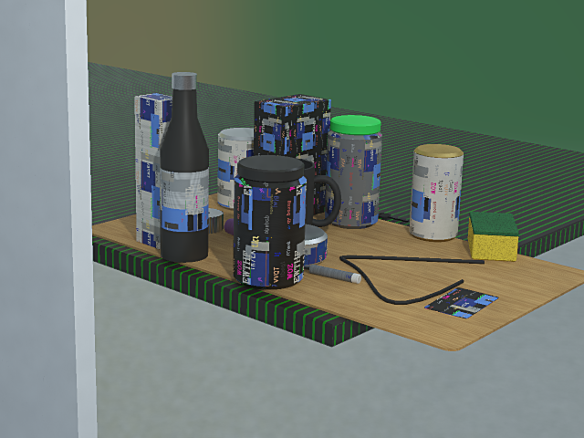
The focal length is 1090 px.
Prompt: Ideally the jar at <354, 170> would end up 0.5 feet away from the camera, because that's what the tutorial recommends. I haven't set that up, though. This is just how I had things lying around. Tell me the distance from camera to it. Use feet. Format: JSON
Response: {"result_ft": 4.9}

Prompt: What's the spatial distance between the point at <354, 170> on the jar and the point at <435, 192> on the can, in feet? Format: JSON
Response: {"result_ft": 0.4}

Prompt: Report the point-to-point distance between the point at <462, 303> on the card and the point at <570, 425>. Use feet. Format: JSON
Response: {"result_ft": 6.3}

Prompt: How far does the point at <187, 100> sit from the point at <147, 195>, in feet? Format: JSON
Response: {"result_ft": 0.5}

